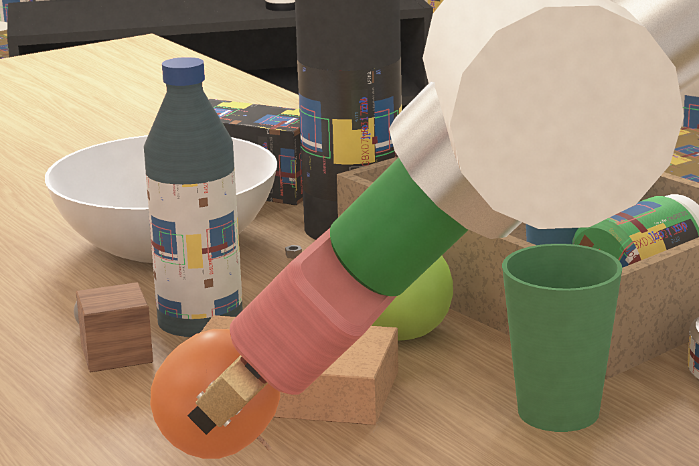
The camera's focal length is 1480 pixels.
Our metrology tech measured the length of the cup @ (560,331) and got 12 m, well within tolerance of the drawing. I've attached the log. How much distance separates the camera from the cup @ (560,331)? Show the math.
12 m can't be right, so I'll go by the picture.
True size ≈ 12.3 cm
Opposite edges: (536, 427), (566, 243)
Size in the image = sqrt((566 - 536)^2 + (427 - 243)^2) = 186 px
Depth = focal length * true size / size in the image = 1480 * 12.3 / 186 = 97.9 cm
